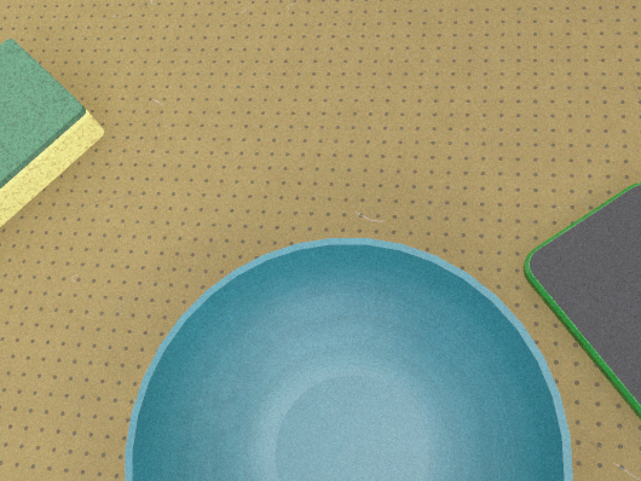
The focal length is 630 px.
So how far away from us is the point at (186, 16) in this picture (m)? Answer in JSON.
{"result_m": 0.391}

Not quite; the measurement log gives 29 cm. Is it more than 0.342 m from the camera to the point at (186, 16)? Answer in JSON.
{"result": false}

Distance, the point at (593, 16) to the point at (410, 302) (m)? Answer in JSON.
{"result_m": 0.146}

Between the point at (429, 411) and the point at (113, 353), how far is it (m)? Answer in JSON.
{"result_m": 0.117}

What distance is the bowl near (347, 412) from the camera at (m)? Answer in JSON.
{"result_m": 0.21}

